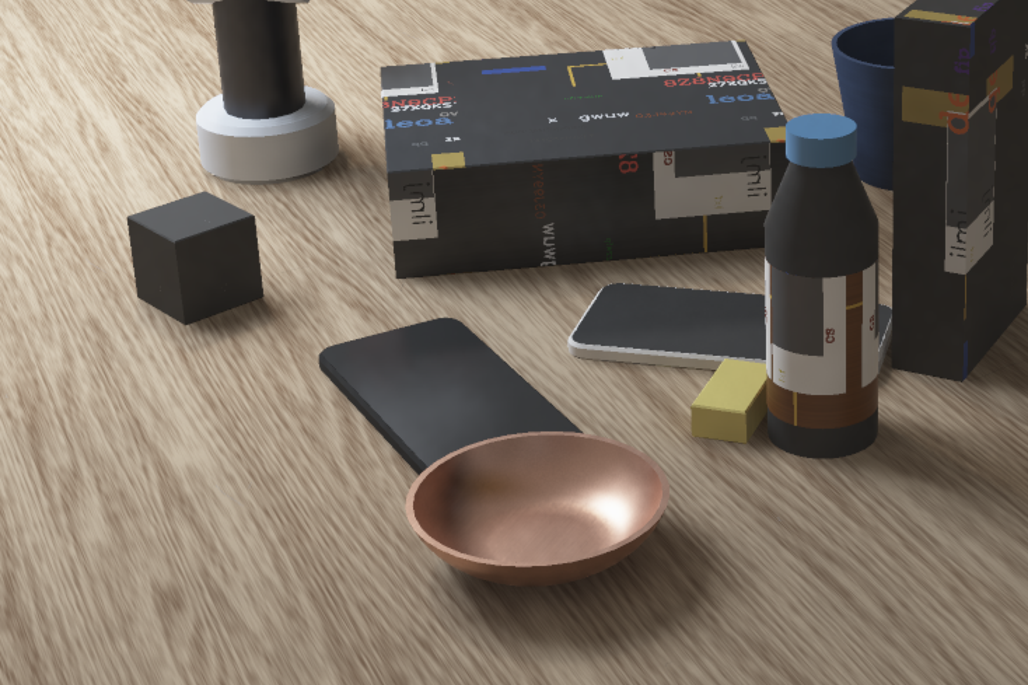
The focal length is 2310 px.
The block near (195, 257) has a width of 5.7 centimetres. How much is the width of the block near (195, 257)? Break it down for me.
Real size = 5.7 cm (from the question)
There's nothing to calculate: the width is 5.7 cm.
